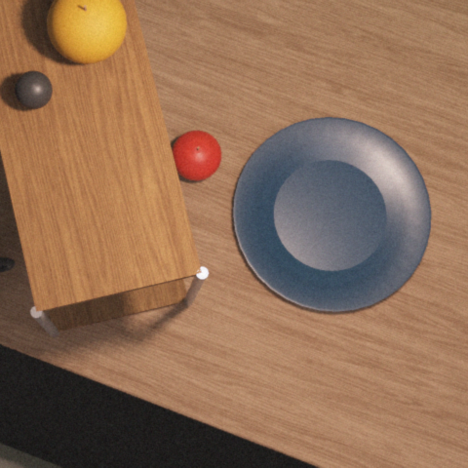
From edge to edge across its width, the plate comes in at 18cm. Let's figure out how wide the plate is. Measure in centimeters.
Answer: 18cm.
